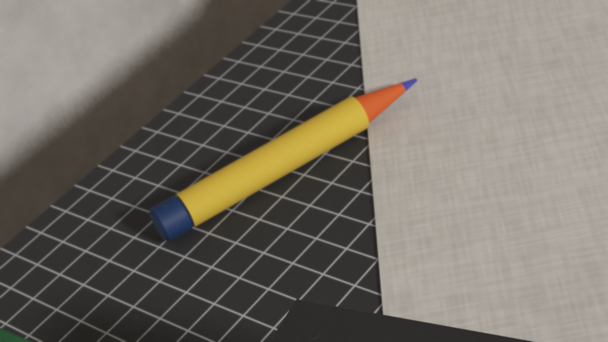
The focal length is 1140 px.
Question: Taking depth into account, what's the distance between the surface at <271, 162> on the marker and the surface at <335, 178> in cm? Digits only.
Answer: 2.3

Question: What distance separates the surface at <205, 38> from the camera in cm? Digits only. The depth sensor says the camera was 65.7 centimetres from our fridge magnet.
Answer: 70.6

